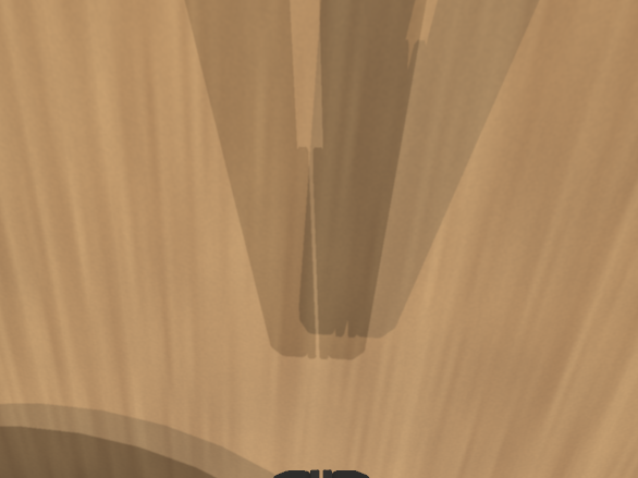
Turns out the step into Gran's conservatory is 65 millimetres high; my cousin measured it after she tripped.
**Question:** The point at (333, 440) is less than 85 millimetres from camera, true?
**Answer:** No

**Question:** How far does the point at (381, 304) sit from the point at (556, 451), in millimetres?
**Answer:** Straight line: 53 millimetres.

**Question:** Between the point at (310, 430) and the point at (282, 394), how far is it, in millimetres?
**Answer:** That's roughly 12 millimetres.

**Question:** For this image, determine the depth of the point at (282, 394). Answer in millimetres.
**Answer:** Roughly 109 millimetres.

